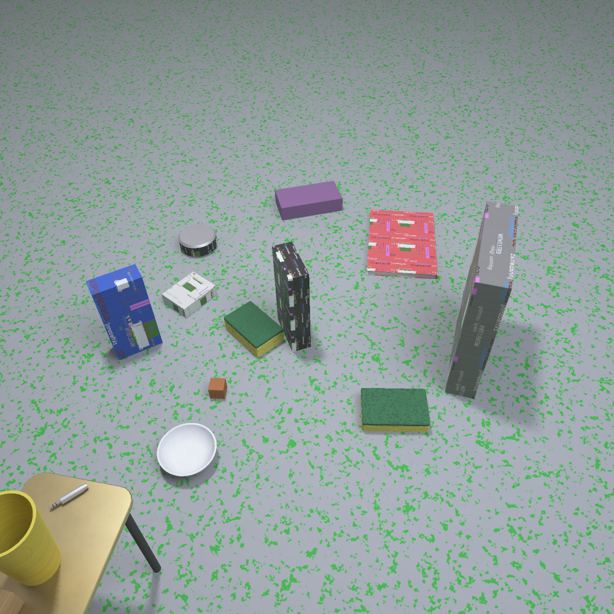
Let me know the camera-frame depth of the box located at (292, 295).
97 cm
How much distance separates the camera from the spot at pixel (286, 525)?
84.7 cm
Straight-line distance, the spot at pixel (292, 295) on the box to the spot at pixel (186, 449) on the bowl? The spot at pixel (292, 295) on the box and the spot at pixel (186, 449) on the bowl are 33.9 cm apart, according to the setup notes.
33.9 cm
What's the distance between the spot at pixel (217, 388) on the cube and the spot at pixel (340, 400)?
23.7 cm
